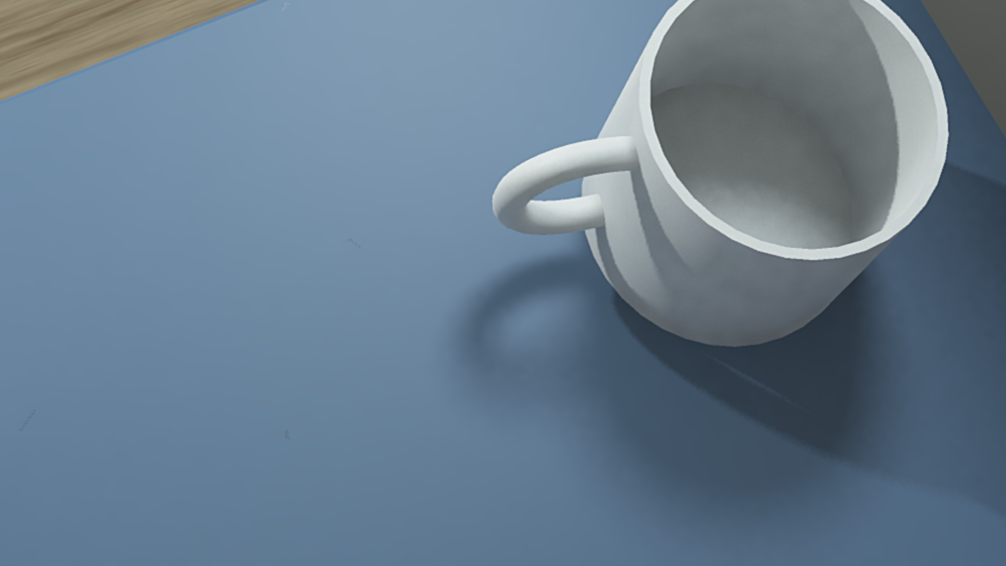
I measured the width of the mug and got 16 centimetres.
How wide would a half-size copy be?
8 centimetres
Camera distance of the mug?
88.1 centimetres
